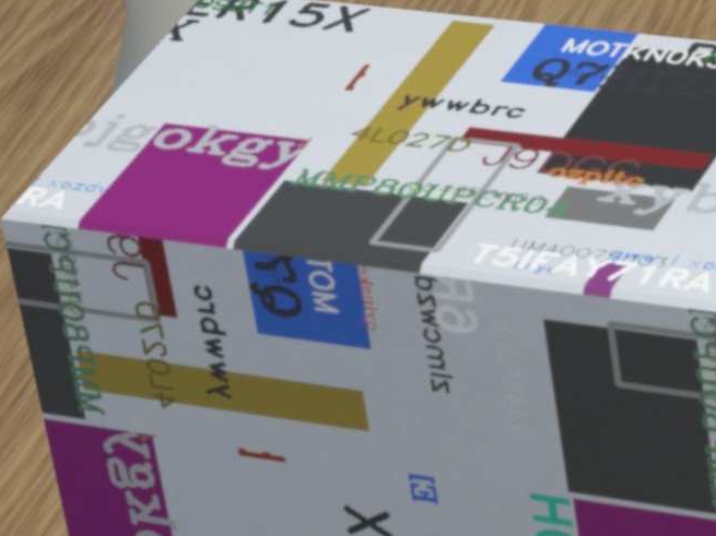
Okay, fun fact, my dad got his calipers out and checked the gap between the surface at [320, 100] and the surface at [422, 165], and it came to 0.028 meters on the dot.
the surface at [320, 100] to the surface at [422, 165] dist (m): 0.028
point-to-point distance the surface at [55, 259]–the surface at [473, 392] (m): 0.07
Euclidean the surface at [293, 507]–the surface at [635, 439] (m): 0.064
